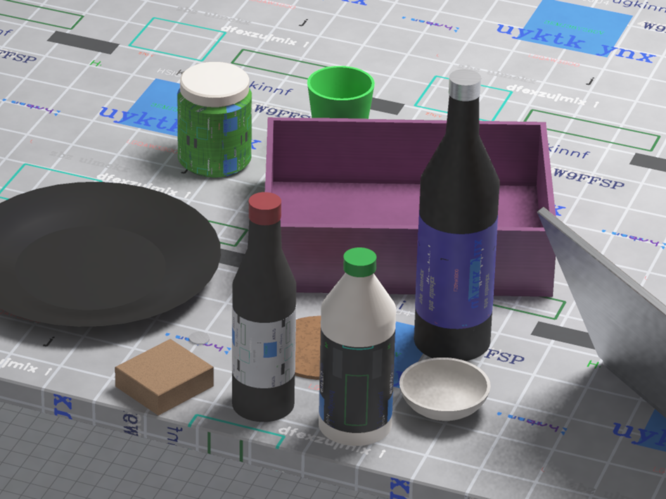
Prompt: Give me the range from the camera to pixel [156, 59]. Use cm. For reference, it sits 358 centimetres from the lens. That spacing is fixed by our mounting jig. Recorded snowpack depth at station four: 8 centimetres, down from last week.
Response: 358

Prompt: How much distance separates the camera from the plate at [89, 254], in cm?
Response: 324

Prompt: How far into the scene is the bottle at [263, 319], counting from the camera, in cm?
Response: 295

